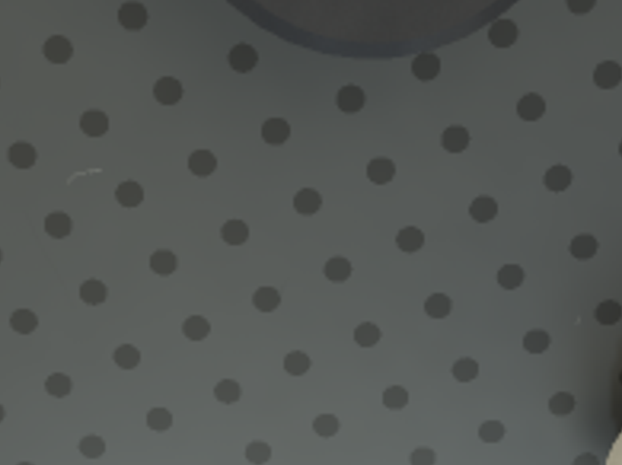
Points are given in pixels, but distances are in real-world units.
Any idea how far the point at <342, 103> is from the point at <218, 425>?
around 8.9 centimeters

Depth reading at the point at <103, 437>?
around 30.8 centimeters

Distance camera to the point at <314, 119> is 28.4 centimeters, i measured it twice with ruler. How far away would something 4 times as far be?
113.6 centimeters

